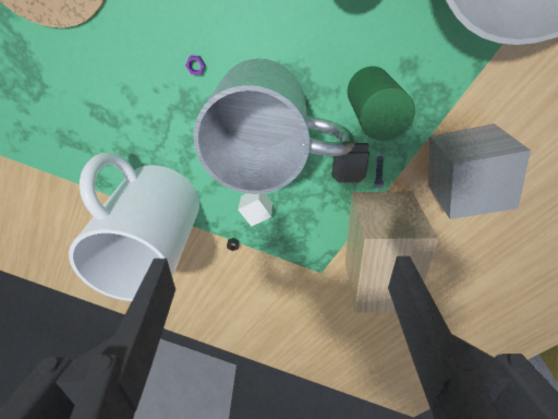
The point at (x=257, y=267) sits 15.5 inches from the camera.
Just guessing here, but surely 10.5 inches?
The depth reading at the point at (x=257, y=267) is 15.5 inches.
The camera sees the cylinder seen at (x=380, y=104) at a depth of 8.4 inches.
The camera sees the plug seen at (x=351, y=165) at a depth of 11.8 inches.
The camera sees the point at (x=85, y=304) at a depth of 65.2 inches.
